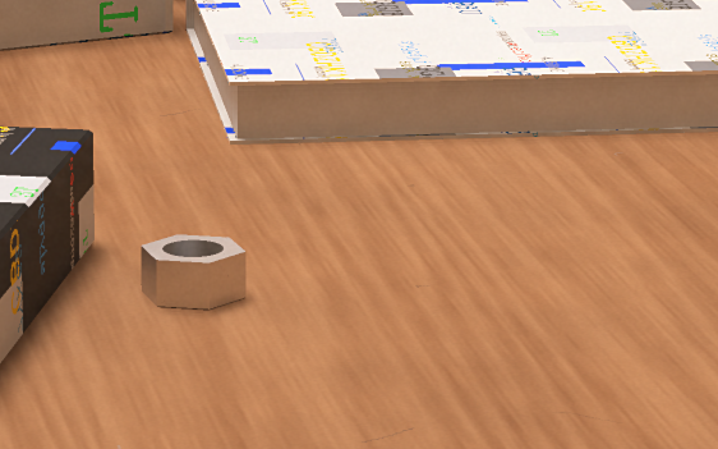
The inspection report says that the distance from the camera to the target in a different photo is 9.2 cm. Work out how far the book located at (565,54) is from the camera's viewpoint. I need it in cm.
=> 84.1
